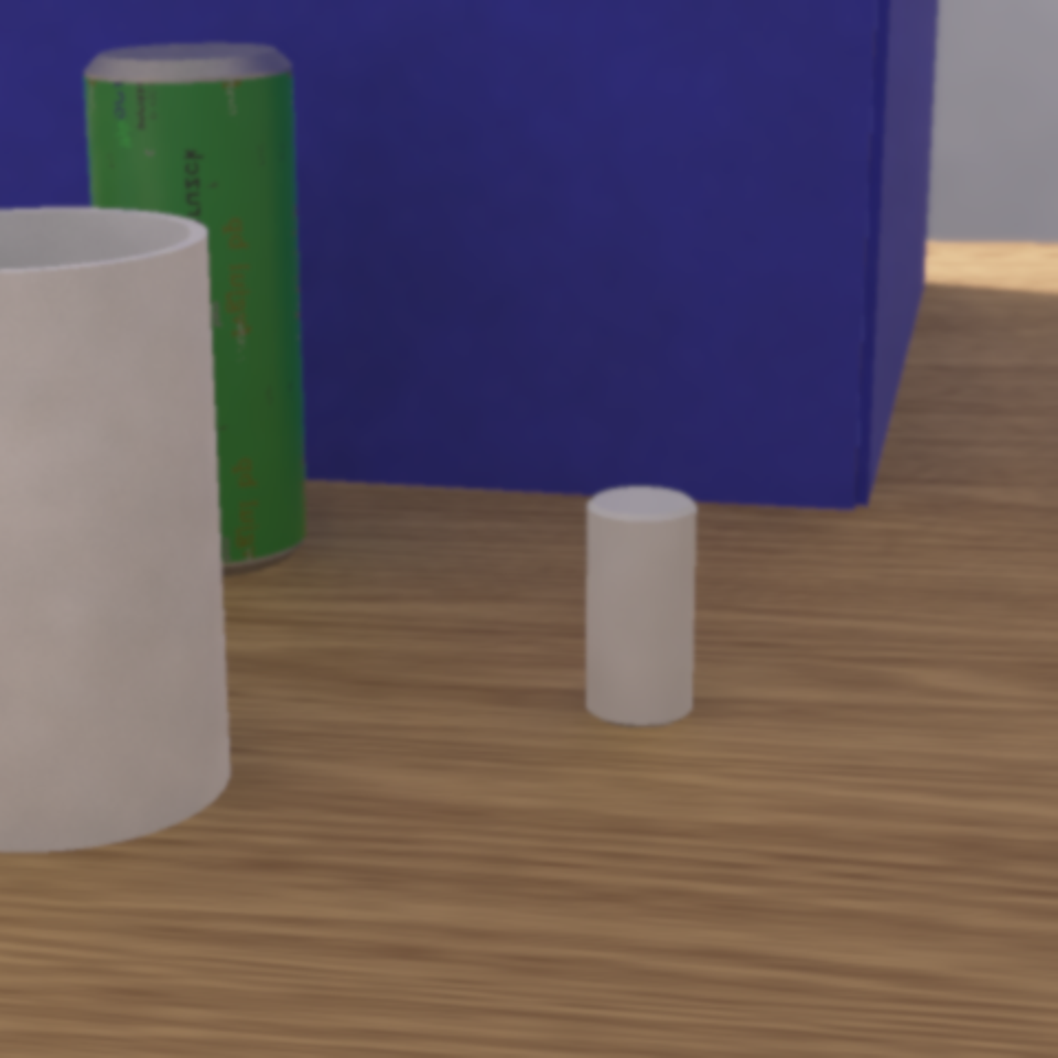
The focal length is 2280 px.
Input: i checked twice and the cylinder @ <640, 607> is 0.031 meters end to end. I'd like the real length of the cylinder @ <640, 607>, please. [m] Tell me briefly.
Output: The answer is 0.031 meters.
